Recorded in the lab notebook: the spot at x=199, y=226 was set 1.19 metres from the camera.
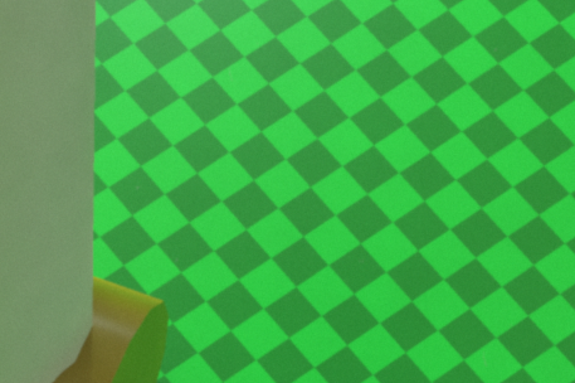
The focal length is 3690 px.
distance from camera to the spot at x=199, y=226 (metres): 1.19
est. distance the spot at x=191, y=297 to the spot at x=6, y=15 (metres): 0.3
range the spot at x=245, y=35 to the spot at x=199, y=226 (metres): 0.07
